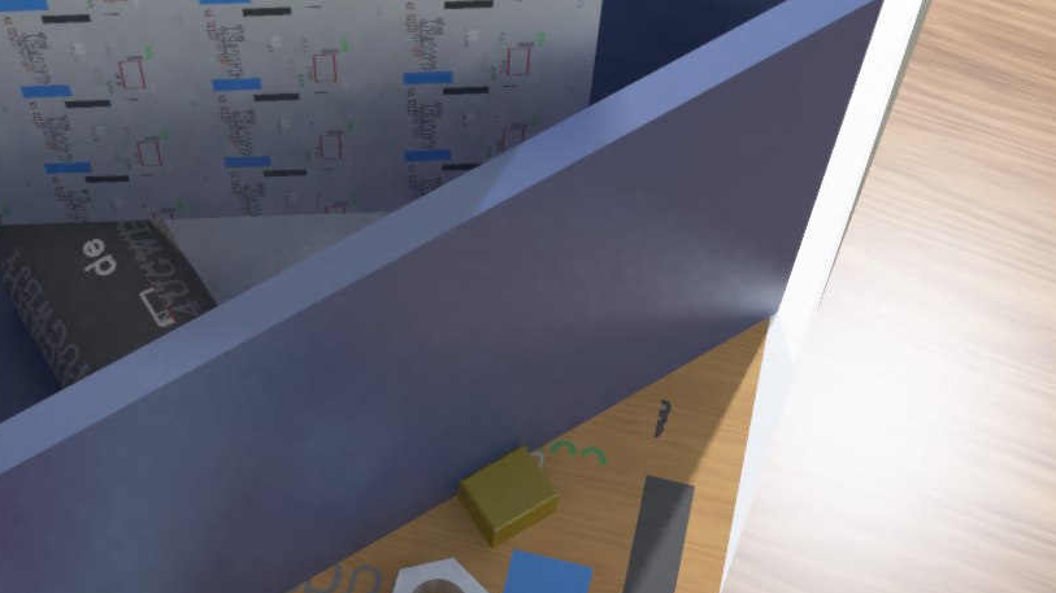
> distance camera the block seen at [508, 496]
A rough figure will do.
95 cm
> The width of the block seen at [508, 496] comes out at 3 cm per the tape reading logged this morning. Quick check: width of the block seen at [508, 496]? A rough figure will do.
3 cm
